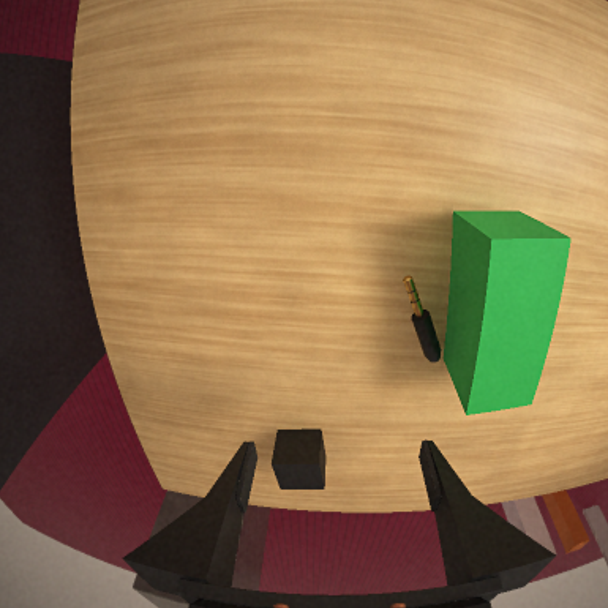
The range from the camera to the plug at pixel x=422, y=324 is 22.1 cm.
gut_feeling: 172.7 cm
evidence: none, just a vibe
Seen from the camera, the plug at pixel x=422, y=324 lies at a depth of 22.1 cm.
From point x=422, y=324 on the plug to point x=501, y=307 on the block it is 6.8 cm.
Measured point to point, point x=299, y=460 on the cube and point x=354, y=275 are 15.4 cm apart.
